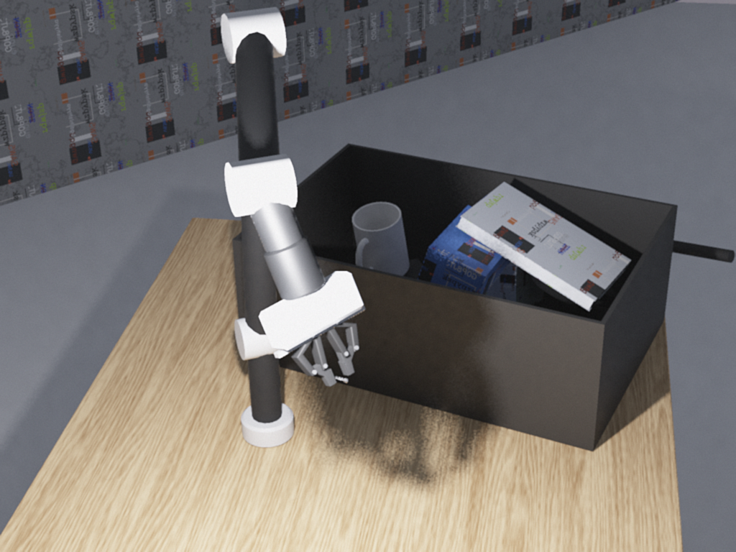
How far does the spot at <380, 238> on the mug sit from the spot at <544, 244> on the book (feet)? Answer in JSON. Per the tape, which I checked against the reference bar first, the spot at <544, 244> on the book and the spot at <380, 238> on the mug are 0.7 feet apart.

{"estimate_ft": 0.7}

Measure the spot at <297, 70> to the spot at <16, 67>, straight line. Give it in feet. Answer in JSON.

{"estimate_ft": 3.1}

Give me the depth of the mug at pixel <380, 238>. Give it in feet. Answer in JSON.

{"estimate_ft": 5.4}

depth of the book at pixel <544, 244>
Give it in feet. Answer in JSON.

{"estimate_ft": 5.2}

